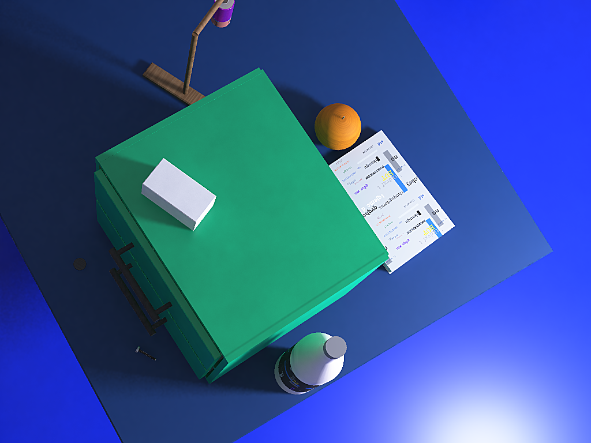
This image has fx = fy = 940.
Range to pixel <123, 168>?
About 133 centimeters.

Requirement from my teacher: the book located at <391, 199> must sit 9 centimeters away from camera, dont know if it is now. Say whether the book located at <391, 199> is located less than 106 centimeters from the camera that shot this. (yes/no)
No.

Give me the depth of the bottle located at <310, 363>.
About 137 centimeters.

